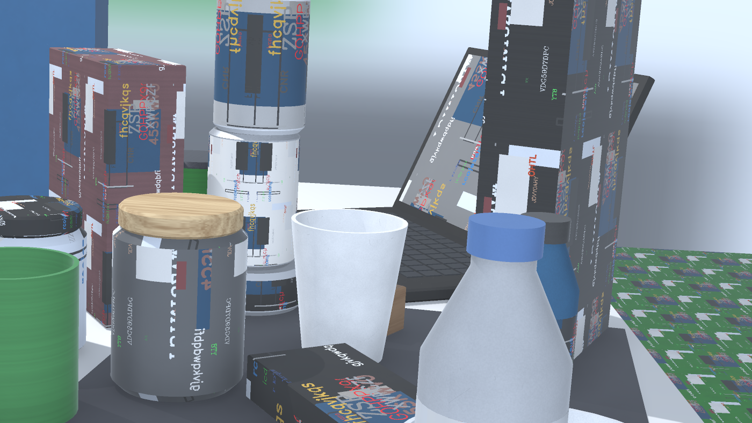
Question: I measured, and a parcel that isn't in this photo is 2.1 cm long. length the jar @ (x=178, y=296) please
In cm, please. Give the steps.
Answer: Distance: about 75.3 cm
Opposite edges: (177, 402), (180, 193)
Apparent size = sqrt((180 - 177)^2 + (402 - 193)^2) = 209 px
Focal length: about 1170 px
True size = distance * apparent size / focal length = 75.3 * 209 / 1170 = 13.5 cm
